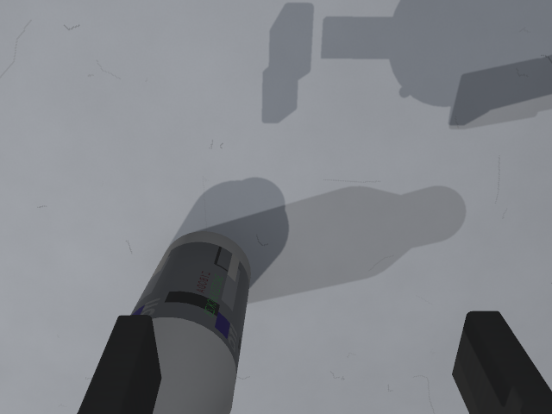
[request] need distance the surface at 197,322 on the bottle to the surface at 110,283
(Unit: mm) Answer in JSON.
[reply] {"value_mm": 116}
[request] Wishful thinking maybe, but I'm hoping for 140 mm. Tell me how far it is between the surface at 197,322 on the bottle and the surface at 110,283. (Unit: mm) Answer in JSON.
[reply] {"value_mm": 116}
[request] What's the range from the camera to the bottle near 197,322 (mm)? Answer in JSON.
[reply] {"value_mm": 189}
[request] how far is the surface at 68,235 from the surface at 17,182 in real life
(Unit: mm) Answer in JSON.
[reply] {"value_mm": 40}
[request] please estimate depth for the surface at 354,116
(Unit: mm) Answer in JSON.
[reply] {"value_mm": 245}
